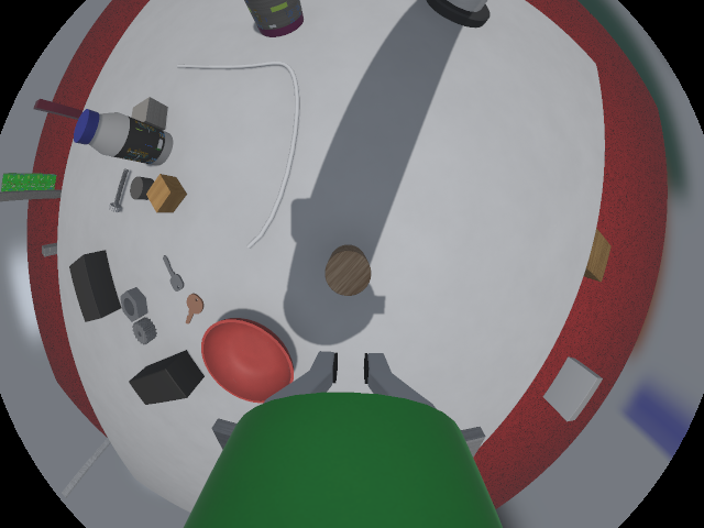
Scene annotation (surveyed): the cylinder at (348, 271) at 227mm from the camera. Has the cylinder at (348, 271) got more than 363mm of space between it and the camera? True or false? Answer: False
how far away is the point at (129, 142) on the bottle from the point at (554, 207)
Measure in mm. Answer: 621
